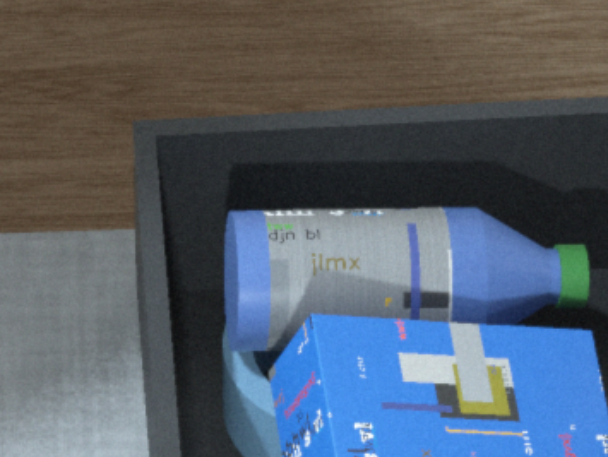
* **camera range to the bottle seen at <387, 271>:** 7.1 feet
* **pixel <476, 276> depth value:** 7.1 feet
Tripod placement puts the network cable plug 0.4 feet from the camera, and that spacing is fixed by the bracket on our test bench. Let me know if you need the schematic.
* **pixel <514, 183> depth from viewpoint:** 7.4 feet
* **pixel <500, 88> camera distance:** 9 feet
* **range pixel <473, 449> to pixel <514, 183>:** 0.6 feet
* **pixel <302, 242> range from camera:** 7.1 feet
